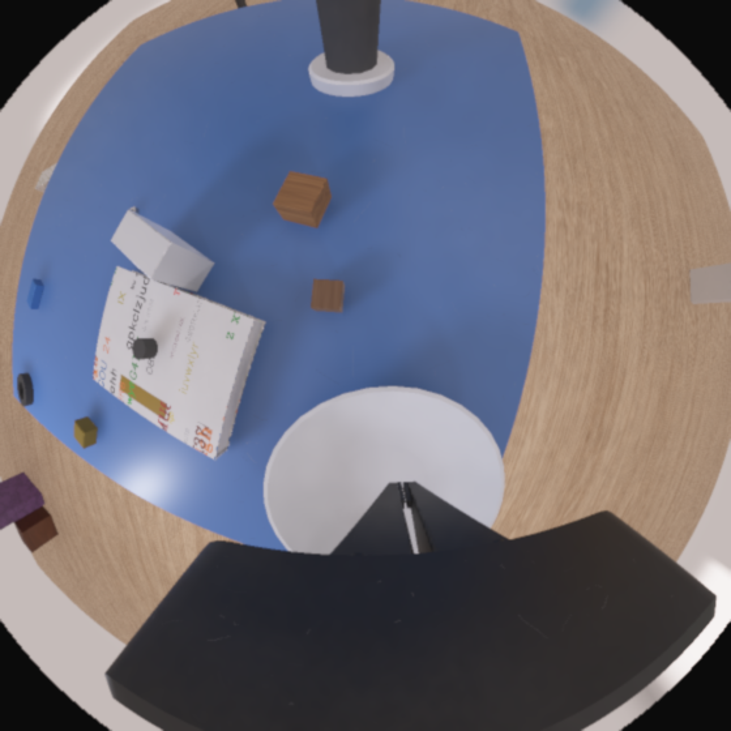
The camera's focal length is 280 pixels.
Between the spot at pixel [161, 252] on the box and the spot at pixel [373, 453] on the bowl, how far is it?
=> 9 in
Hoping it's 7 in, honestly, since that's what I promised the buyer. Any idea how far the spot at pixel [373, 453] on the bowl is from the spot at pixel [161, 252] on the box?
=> 9 in
